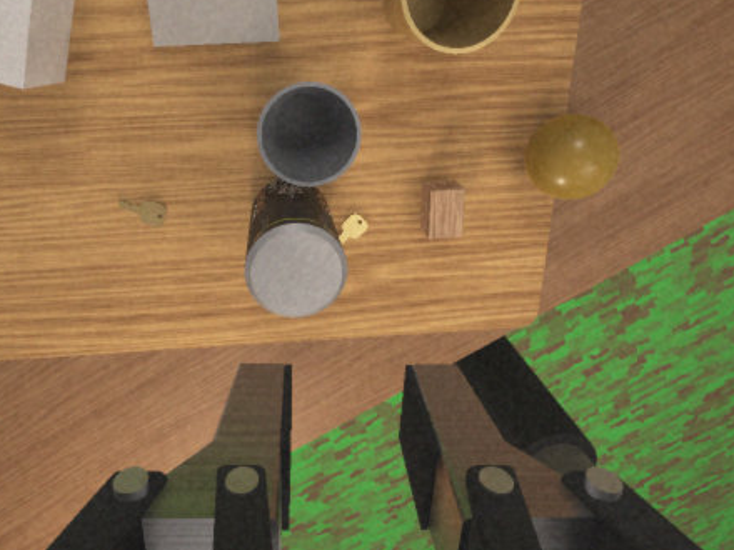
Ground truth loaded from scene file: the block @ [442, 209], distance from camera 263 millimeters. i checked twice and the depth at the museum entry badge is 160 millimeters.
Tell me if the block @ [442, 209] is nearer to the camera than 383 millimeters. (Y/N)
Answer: Y
